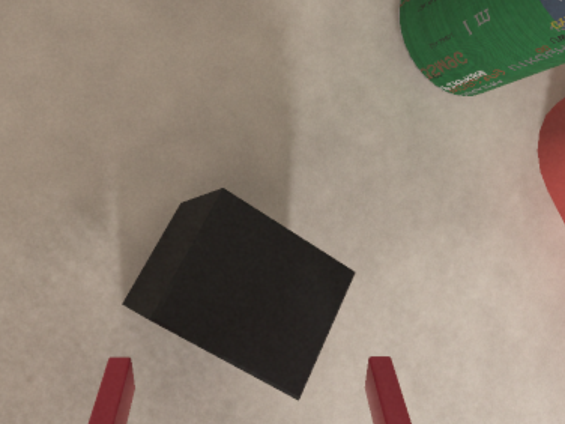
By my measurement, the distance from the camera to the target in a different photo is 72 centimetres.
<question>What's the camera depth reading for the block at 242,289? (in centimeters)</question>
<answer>~15.2 centimetres</answer>
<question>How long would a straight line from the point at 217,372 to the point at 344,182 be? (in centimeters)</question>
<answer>~9.1 centimetres</answer>
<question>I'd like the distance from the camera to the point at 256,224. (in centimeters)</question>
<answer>~15.5 centimetres</answer>
